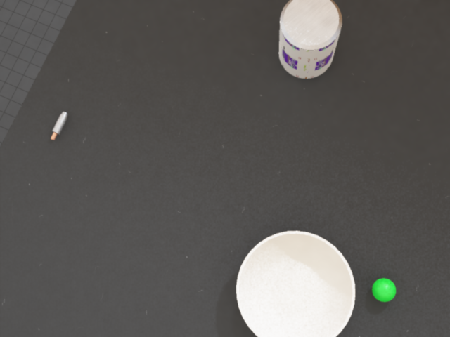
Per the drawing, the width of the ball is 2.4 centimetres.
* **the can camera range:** 60.4 centimetres
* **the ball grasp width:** 2.4 centimetres
